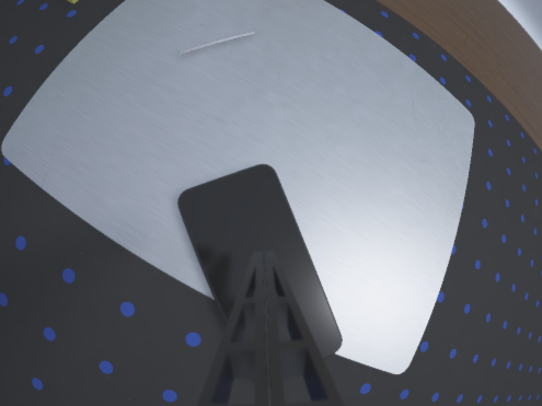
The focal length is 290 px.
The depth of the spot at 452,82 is 303 mm.
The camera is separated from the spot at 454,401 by 224 mm.
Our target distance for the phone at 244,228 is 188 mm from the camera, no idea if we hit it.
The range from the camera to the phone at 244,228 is 195 mm.
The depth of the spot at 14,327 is 145 mm.
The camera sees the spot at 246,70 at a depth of 228 mm.
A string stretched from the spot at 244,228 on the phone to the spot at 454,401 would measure 313 mm.
